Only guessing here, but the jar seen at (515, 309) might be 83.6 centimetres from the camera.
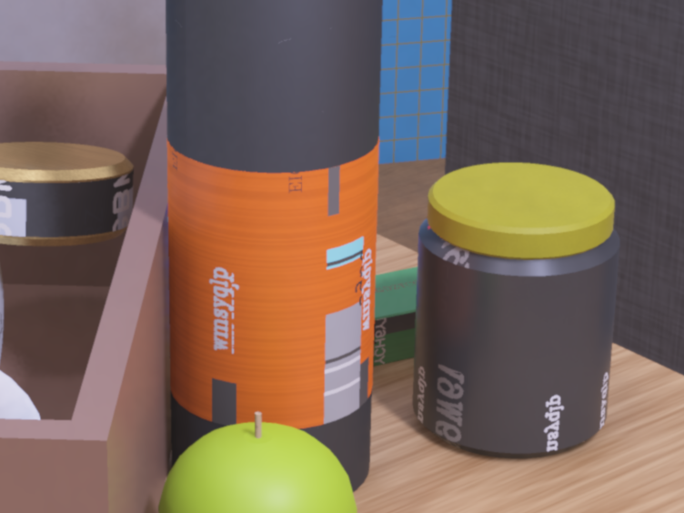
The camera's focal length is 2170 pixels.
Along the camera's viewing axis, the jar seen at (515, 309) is 93.7 centimetres out.
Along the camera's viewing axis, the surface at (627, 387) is 104 centimetres out.
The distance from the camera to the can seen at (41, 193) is 97.8 centimetres.
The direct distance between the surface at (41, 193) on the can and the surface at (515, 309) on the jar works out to 22 centimetres.
